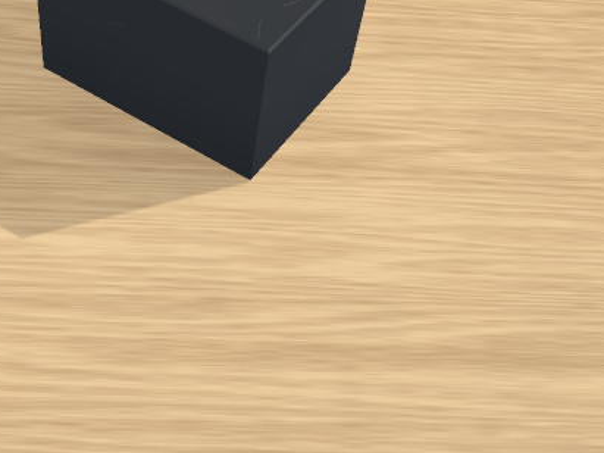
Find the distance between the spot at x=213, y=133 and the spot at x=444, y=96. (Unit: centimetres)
10.1 centimeters
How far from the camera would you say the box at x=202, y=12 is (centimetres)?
30.2 centimeters
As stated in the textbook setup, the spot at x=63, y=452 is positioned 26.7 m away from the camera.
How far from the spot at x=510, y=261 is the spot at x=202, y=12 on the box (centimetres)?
13.4 centimeters
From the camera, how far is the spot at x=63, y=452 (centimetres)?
I think there's been a mix-up: it looks like 26.7 centimeters, not 26.7 m.
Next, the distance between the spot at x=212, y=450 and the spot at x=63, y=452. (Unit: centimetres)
4.2 centimeters
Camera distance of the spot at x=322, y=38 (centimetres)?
33.4 centimeters
